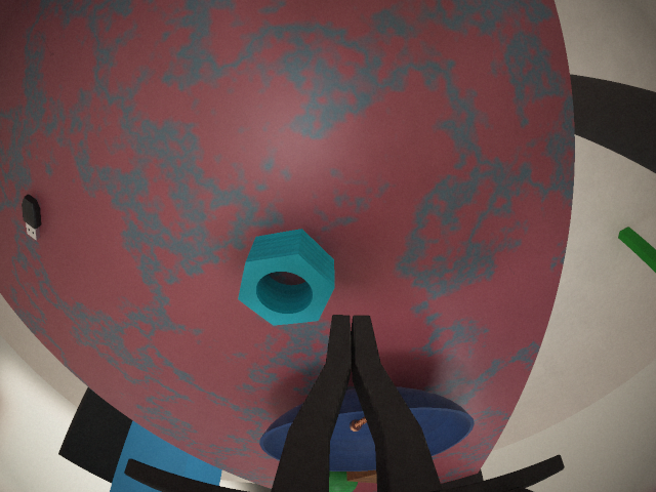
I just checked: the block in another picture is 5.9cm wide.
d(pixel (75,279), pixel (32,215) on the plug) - 5.7cm.
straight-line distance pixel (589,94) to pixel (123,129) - 44.1cm.
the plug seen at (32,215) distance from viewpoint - 11cm.
